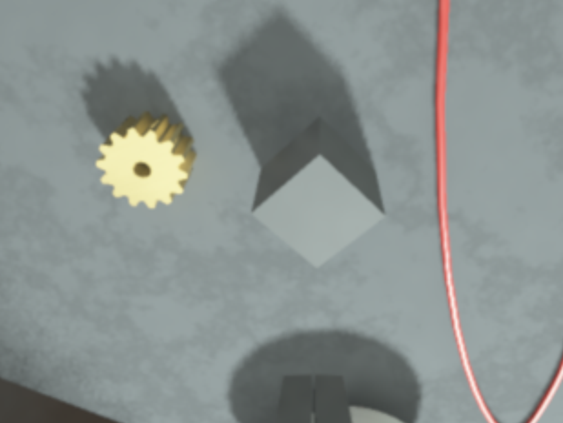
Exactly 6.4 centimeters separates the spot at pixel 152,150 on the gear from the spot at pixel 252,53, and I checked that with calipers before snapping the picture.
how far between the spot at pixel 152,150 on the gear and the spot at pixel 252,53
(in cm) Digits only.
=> 6.4
